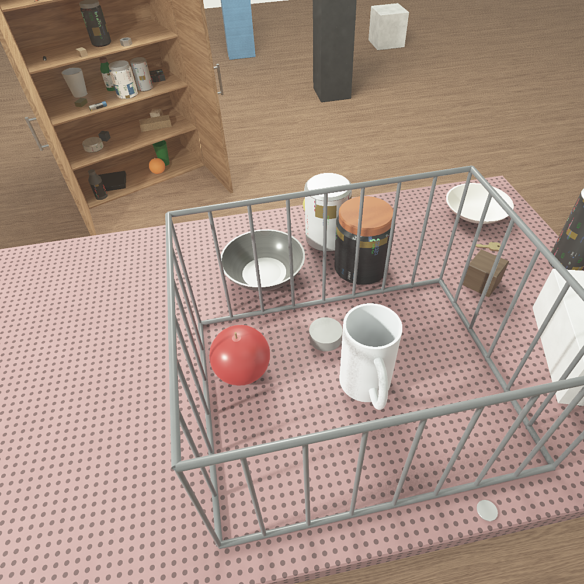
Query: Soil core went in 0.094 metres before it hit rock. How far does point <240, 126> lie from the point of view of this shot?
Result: 2.613 metres
